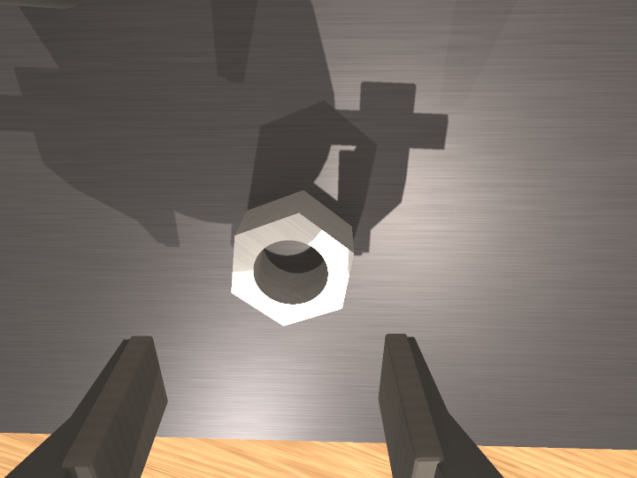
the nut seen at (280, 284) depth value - 0.151 m
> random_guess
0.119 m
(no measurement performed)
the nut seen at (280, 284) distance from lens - 0.151 m
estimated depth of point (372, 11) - 0.119 m
